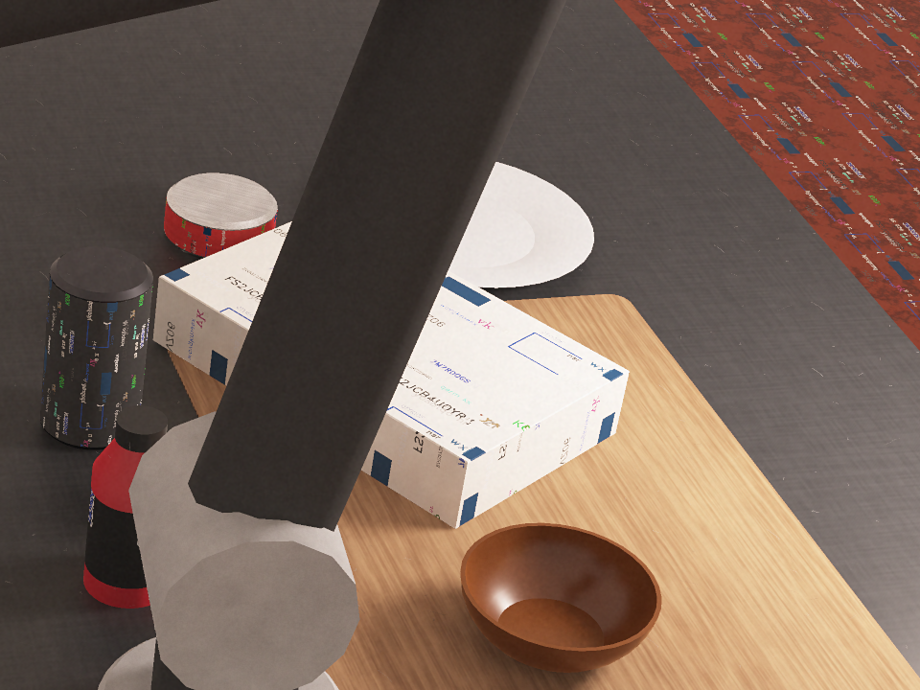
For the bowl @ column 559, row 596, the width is 0.12 m.
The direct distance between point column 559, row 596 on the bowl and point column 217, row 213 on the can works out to 0.46 m.
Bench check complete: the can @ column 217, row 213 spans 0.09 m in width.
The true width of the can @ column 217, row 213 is 0.09 m.
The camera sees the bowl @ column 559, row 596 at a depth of 1.53 m.
